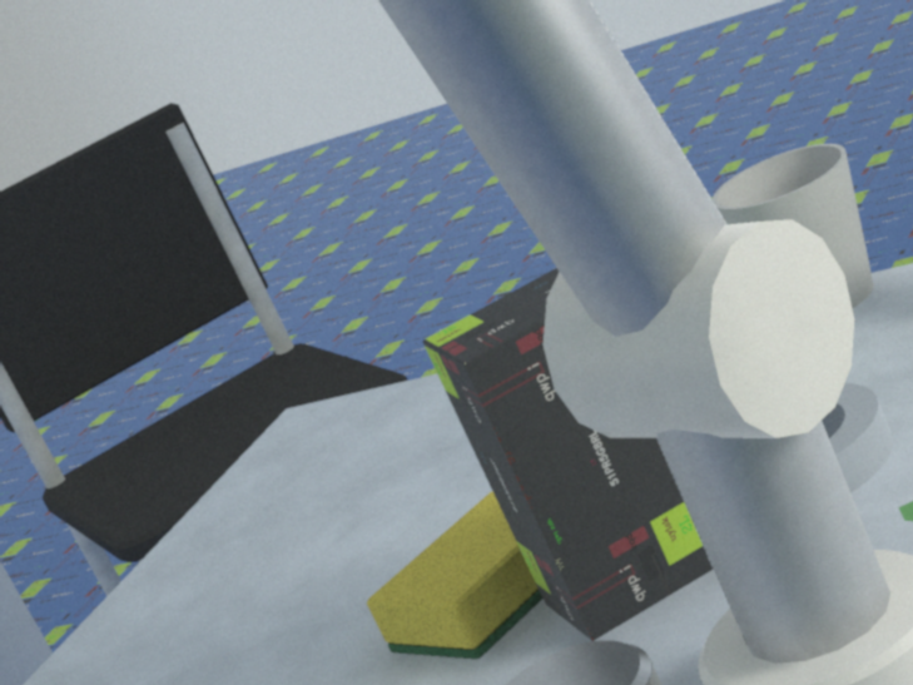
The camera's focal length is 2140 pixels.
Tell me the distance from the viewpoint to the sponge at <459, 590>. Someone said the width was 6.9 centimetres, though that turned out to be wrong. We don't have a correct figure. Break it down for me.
Physical size ≈ 9.2 cm
Opposite edges: (395, 653), (518, 546)
Apparent size = √((518 − 395)² + (653 − 546)²) = 163 px
Distance = focal length × physical size ÷ apparent size = 2140 × 9.2 ÷ 163 = 120.8 cm
